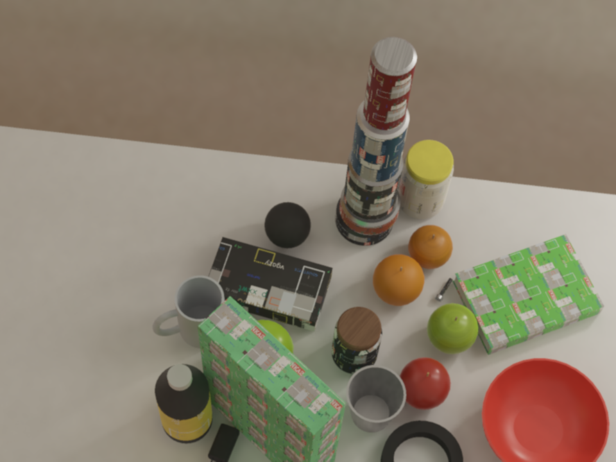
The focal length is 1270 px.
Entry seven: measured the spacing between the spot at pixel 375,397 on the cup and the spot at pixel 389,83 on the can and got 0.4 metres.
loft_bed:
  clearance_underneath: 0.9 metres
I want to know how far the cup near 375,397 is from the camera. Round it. ~1.5 metres
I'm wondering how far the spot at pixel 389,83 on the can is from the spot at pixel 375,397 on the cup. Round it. 0.4 metres
